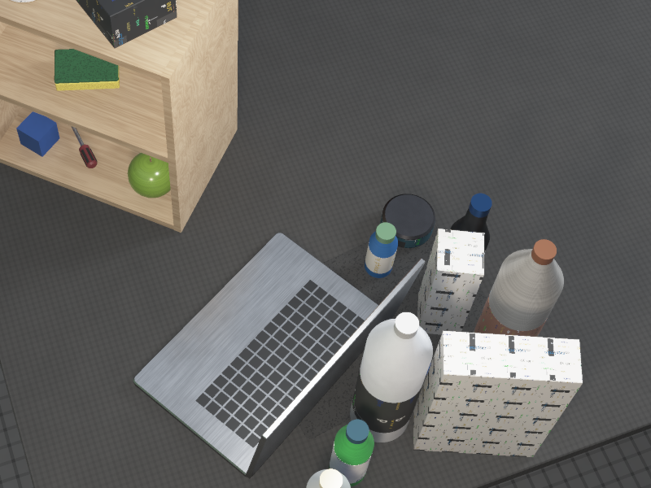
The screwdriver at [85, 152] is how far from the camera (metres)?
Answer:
It's about 1.87 m away.
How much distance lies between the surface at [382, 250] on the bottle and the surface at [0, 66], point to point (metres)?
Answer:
About 0.63 m.
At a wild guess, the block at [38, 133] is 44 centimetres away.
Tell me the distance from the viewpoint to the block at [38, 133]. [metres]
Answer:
Looks like 1.85 m.
